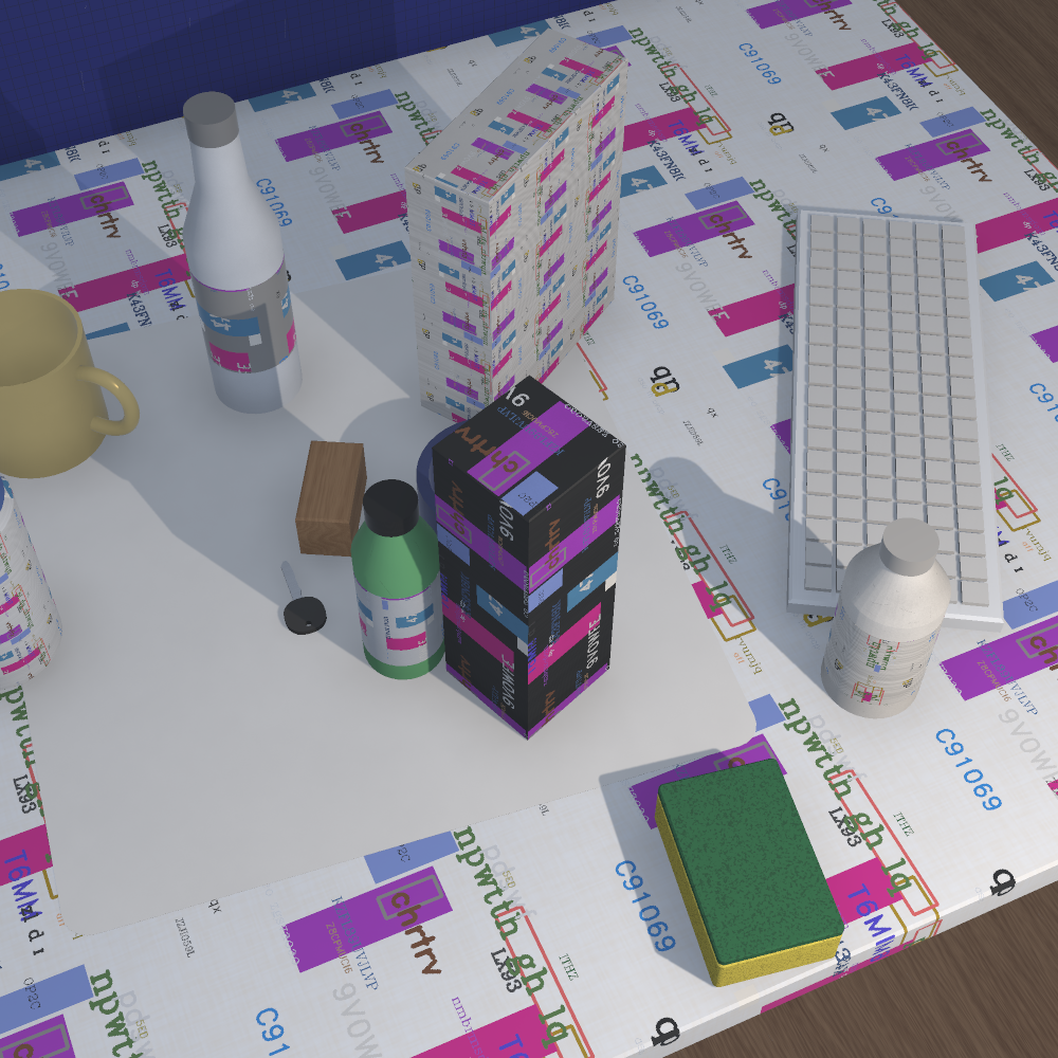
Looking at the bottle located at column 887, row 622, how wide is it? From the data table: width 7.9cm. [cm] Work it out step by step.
Physical span = 7.9 cm, as given
There's nothing to calculate: the width is 7.9 cm.
